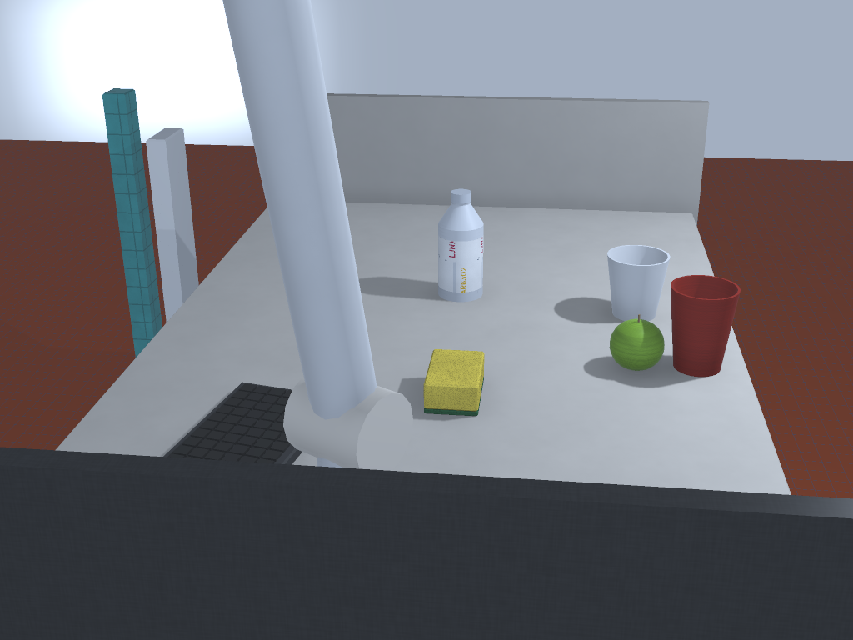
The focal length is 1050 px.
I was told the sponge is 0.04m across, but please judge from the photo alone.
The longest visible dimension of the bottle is 0.16m.
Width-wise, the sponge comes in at 0.07m.
